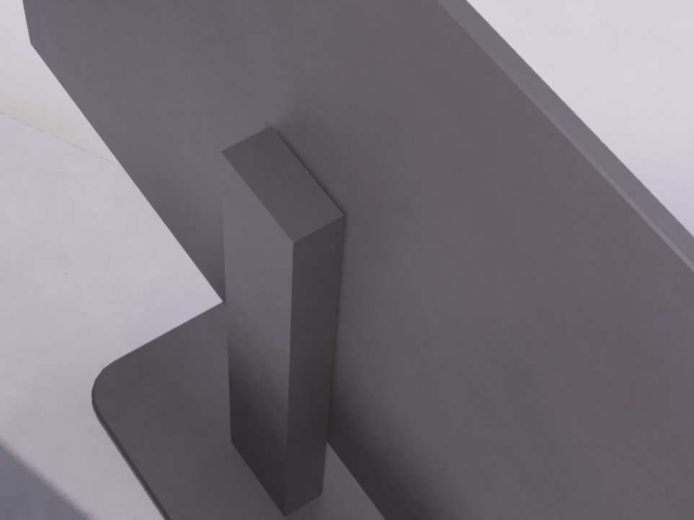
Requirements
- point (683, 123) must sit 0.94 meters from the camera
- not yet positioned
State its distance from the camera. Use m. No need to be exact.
1.81 meters
